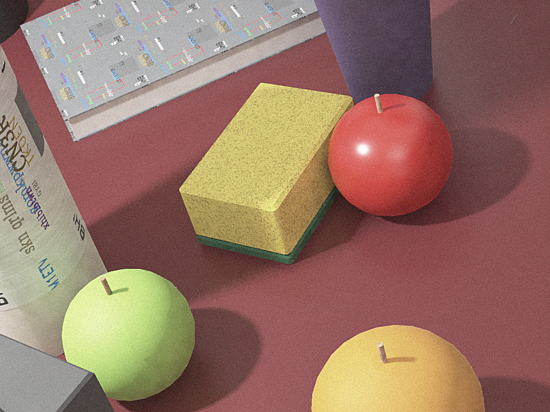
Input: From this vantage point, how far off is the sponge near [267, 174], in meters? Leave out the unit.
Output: 0.598
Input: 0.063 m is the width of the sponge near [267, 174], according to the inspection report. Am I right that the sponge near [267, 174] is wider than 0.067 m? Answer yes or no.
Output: No.
